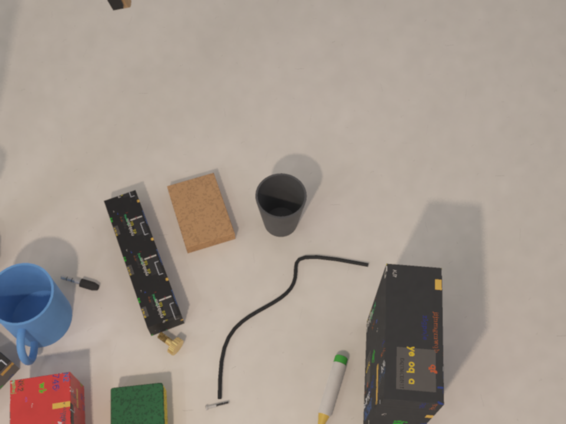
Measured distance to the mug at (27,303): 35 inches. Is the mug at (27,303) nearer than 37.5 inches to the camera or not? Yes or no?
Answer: yes
